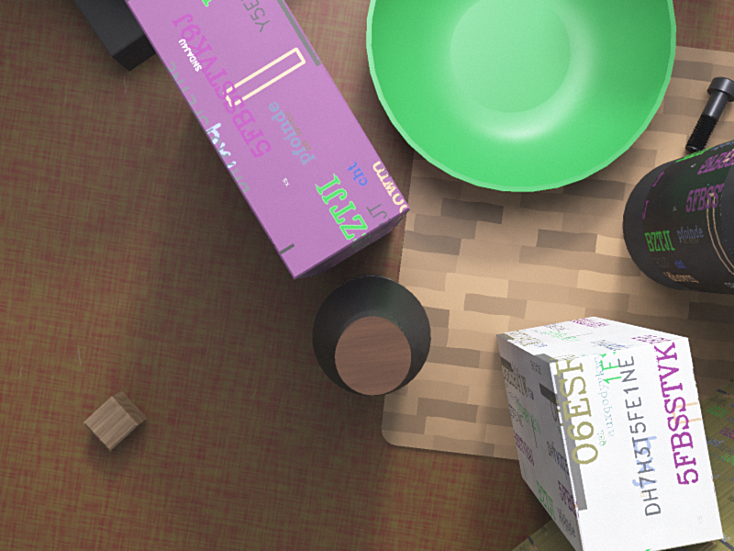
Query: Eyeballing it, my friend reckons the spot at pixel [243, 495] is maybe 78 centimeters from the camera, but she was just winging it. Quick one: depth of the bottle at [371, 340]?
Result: The camera sees the bottle at [371, 340] at a depth of 33 centimeters.
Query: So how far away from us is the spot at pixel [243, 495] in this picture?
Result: The camera sees the spot at pixel [243, 495] at a depth of 56.5 centimeters.
